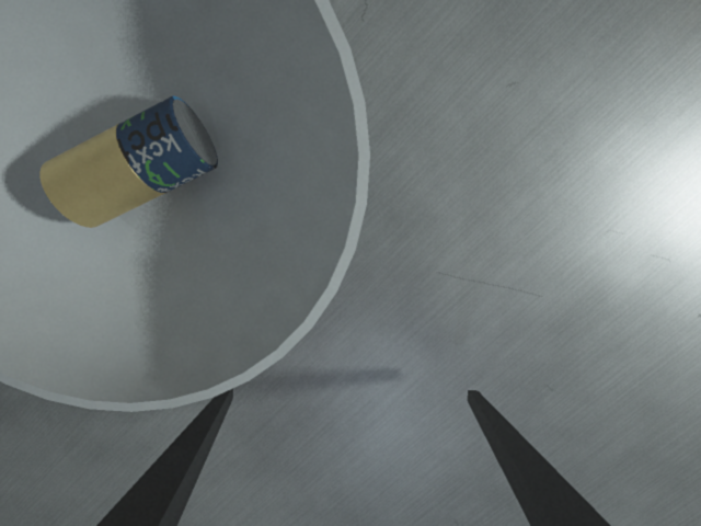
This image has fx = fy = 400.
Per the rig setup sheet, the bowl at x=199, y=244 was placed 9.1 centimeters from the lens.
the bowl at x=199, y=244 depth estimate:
9.1 centimeters.
